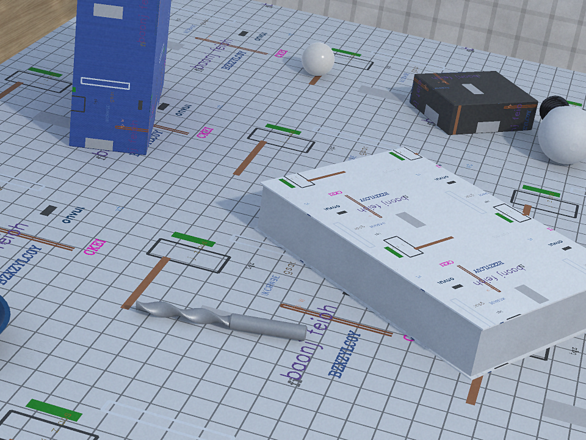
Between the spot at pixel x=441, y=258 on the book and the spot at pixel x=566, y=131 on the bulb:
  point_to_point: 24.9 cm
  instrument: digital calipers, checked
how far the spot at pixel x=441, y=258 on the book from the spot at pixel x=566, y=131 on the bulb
24.9 cm

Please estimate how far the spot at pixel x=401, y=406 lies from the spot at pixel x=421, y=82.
41.4 cm

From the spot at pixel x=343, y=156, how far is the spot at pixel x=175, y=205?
15.6 cm

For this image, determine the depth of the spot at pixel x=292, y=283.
74.8 cm

